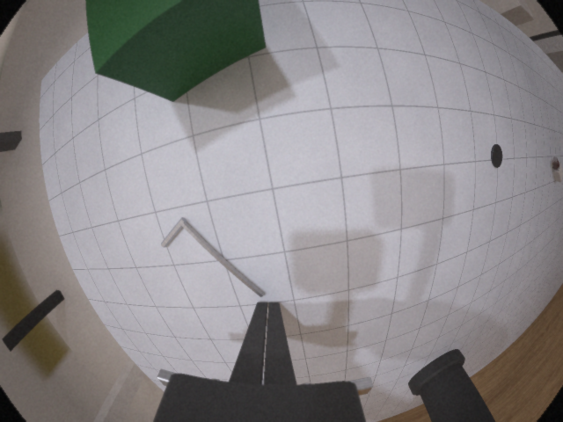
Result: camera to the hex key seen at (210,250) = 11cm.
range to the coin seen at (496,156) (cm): 9
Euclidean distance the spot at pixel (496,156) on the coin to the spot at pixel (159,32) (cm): 21
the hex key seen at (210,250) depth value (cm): 11
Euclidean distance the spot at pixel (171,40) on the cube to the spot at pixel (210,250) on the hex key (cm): 10
